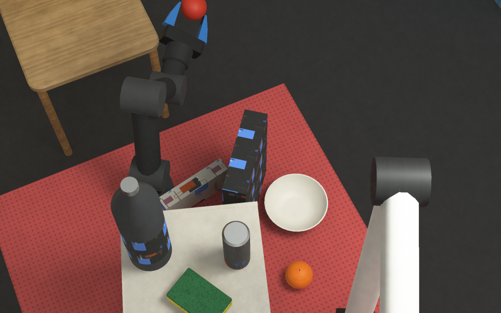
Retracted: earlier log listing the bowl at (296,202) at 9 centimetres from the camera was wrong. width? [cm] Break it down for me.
Depth ≈ 195.3 cm
Endpoints: (264, 202), (327, 202)
Size in the image = 327 - 264 = 63 px
Focal length ≈ 800 px
Actual size = depth × size in the image / focal length = 195.3 × 63 / 800 = 15.4 cm
